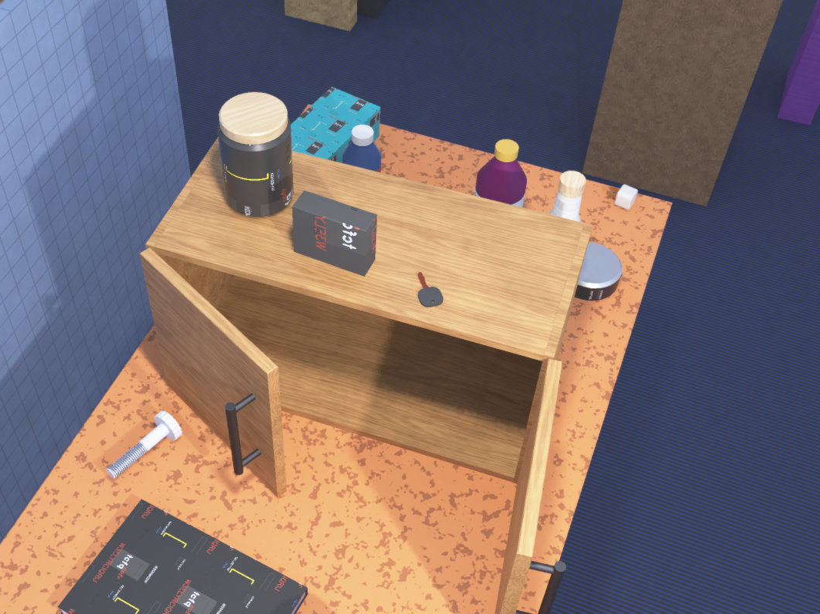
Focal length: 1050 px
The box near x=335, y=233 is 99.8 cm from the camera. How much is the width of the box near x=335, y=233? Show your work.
Depth = 99.8 cm (your figure)
Edge pixels: (292, 219), (375, 247)
Apparent span = √((375 - 292)² + (247 - 219)²) = 88 px
Real span = depth · apparent span / focal length = 99.8 · 88 / 1050 = 8.4 cm
